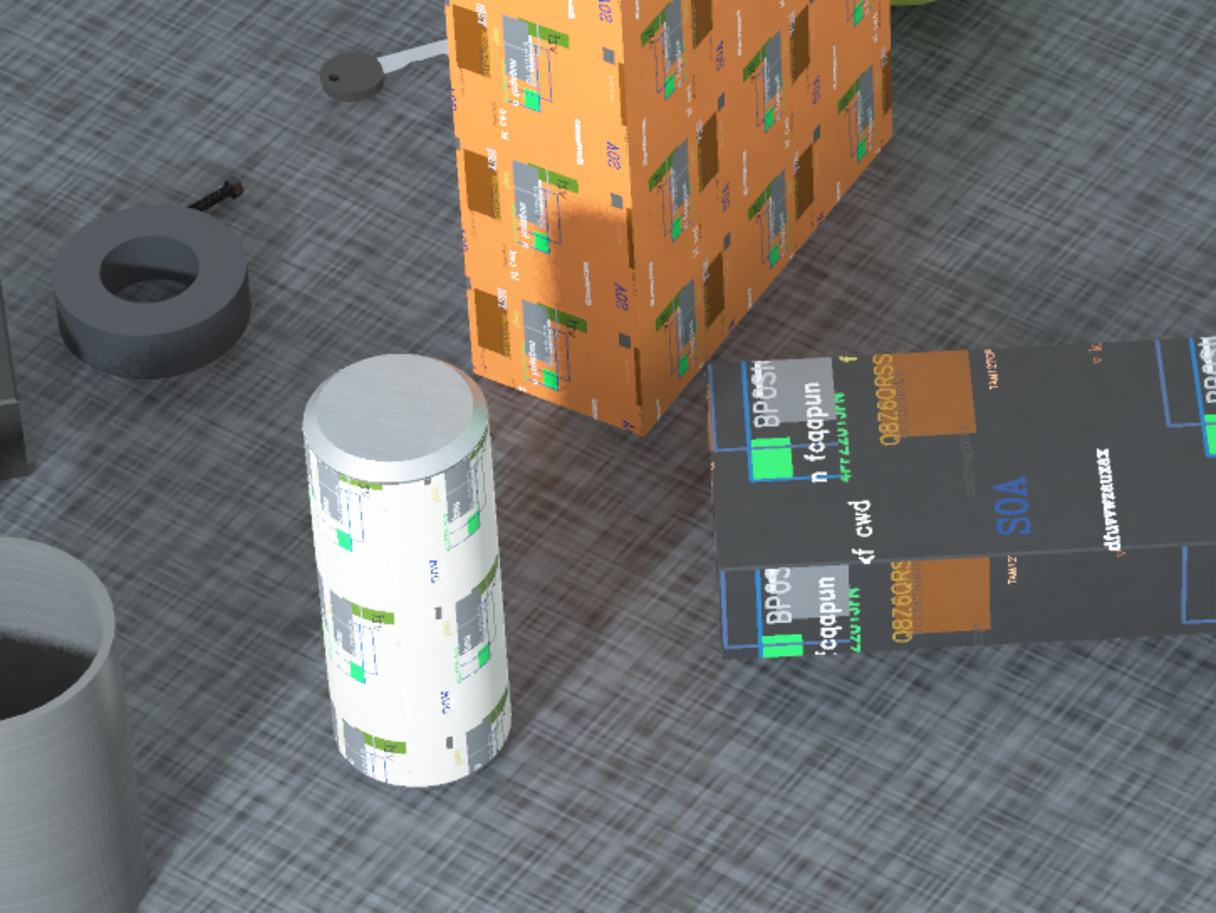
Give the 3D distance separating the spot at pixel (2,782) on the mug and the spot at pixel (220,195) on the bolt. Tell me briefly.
They're about 34 cm apart.
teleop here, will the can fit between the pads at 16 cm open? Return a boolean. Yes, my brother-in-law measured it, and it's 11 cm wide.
true
